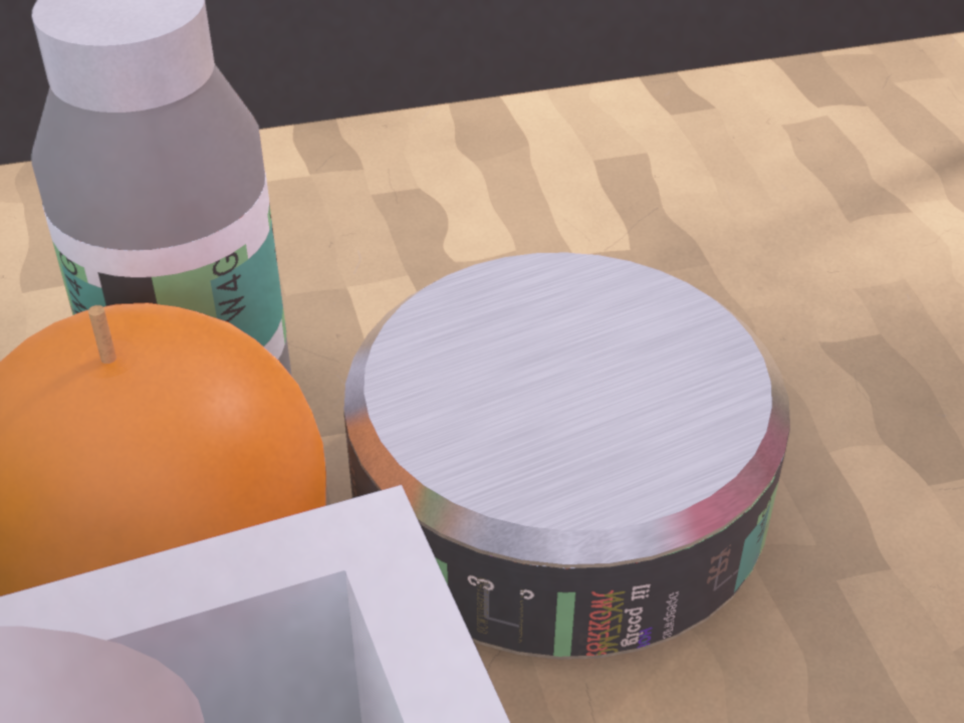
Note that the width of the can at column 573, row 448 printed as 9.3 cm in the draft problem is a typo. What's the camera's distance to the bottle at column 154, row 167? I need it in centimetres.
about 23.2 cm
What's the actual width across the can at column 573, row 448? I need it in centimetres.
about 7.9 cm
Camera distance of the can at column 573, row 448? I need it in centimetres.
about 23.1 cm
